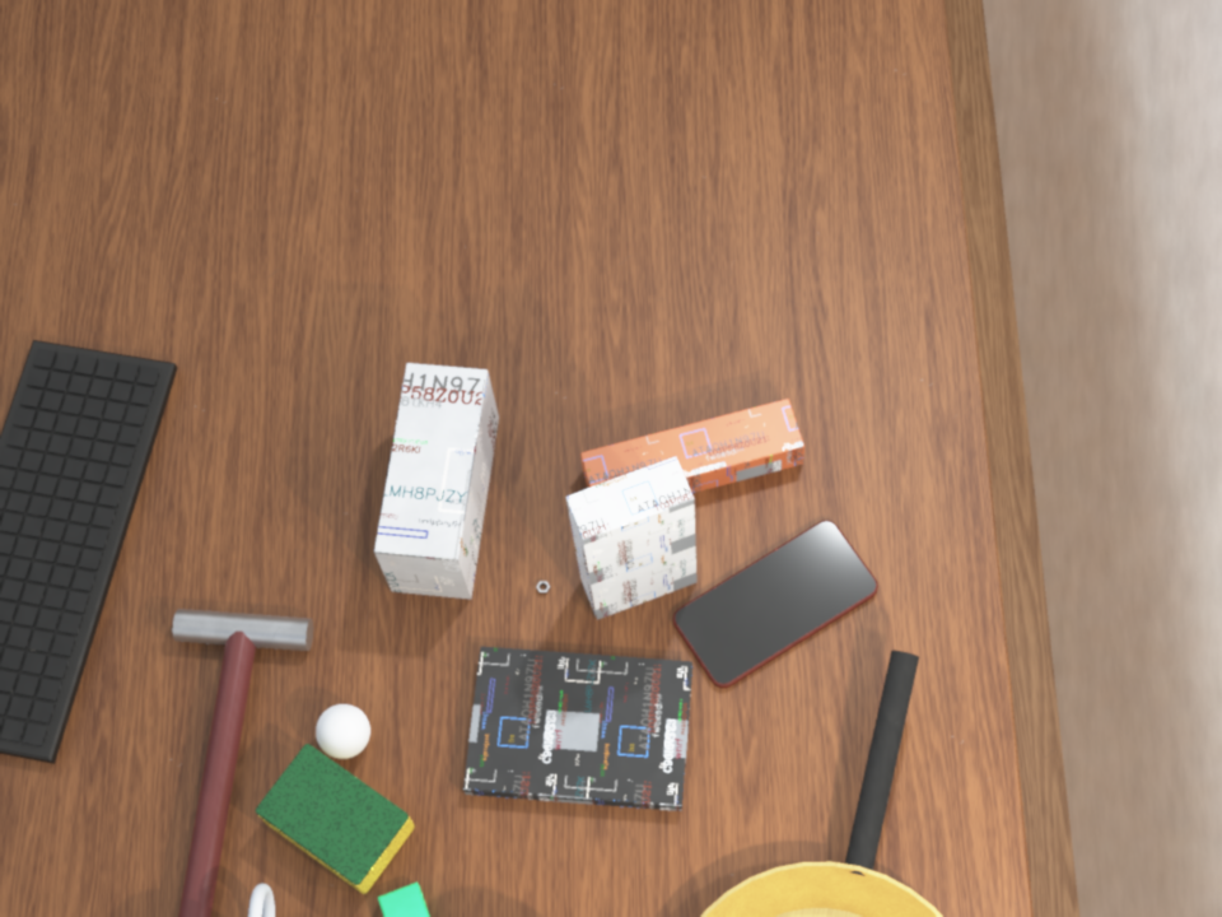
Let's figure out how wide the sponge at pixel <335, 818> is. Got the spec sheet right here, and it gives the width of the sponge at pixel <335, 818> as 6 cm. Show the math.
Actual size ≈ 6.0 cm (your figure)
So the width is 6.0 cm.
